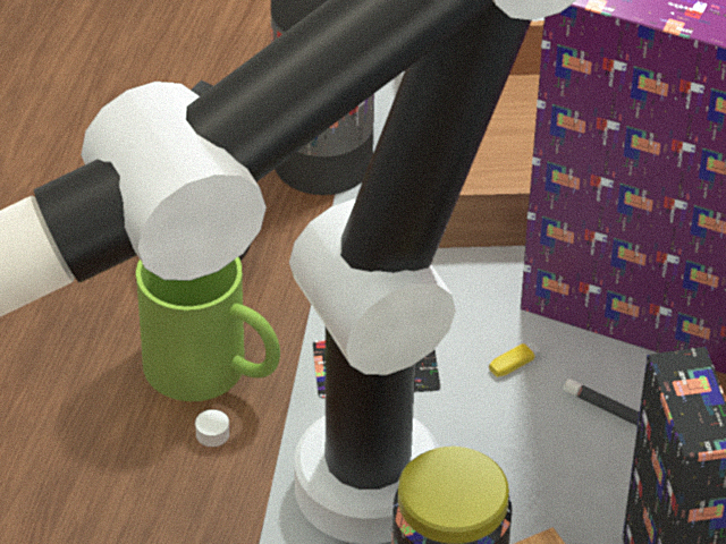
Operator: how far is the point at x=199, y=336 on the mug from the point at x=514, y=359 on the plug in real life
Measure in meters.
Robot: 0.23 m.
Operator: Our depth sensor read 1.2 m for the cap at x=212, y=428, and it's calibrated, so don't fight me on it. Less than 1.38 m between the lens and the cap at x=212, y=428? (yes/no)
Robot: Yes.
